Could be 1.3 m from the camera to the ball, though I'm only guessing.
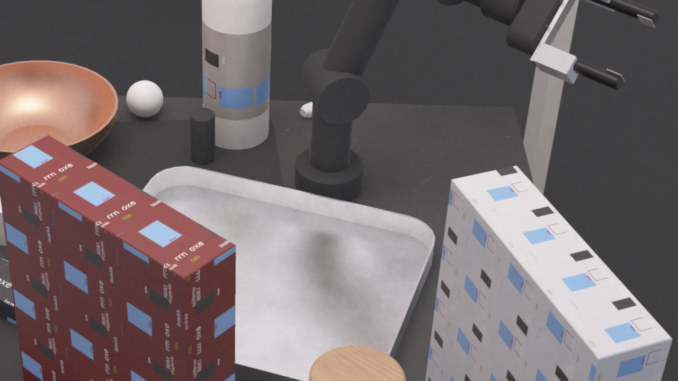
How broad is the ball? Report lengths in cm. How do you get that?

Depth ~ 149.4 cm
Opposite edges: (131, 85), (157, 111)
Span in the image = sqrt((157 - 131)**2 + (111 - 85)**2) = 37 px
Focal length ~ 1290 px
Actual span = depth * span in the image / focal length = 149.4 * 37 / 1290 = 4.3 cm
